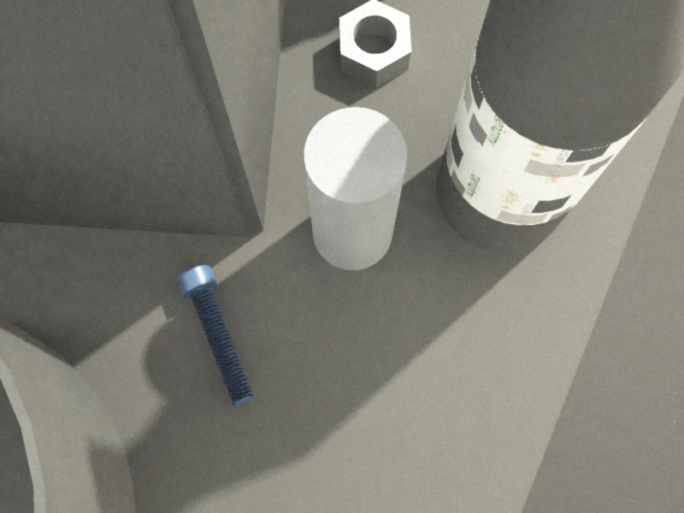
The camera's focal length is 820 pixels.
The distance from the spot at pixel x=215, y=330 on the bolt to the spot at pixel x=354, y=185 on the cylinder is 10.3 cm.
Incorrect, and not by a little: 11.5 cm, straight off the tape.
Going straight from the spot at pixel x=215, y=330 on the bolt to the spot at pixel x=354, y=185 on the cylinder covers 11.5 cm.
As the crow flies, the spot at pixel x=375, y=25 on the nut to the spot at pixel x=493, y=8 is 17.5 cm.
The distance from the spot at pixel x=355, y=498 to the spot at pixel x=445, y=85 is 21.6 cm.
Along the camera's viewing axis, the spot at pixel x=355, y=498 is 38 cm out.
